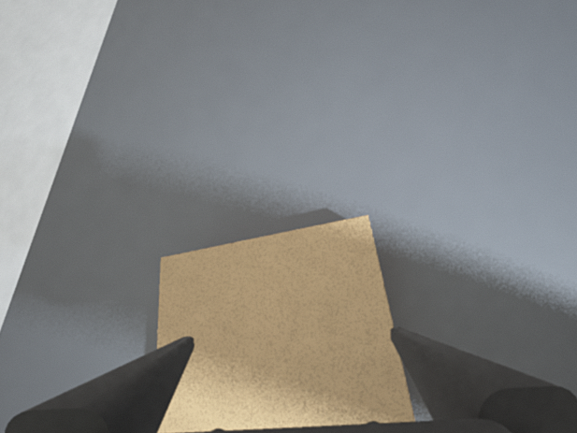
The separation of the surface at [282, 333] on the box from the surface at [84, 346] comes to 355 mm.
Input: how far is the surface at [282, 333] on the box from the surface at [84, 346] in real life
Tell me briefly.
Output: It comes to 355 mm.
